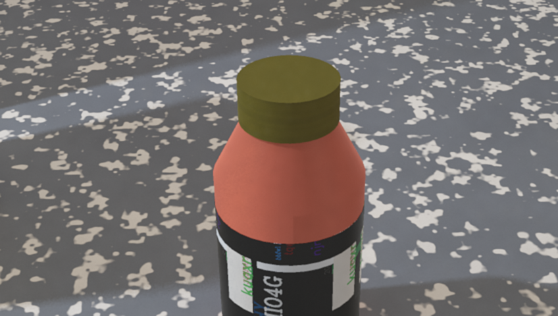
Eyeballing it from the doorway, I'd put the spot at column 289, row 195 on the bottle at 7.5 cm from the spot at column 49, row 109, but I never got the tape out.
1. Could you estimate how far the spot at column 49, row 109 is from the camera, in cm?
44.9 cm
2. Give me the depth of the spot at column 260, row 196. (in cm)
24.8 cm
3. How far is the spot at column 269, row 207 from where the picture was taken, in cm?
24.8 cm
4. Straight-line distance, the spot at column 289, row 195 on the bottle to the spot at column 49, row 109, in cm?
23.9 cm
